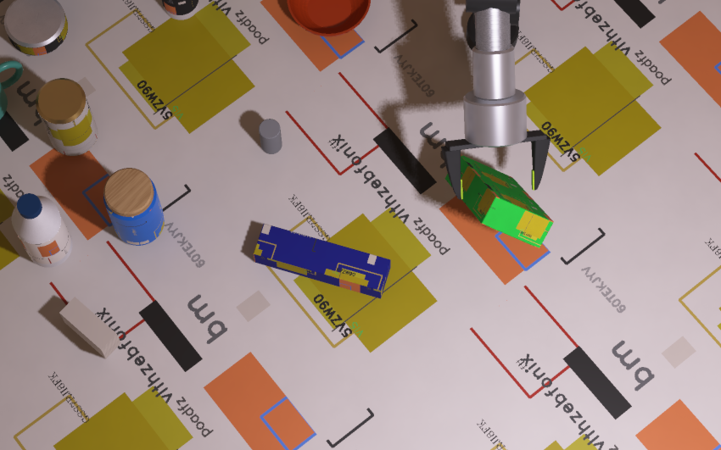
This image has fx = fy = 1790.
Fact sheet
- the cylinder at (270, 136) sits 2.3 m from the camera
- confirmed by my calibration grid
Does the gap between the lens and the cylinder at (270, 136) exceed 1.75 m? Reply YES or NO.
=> YES
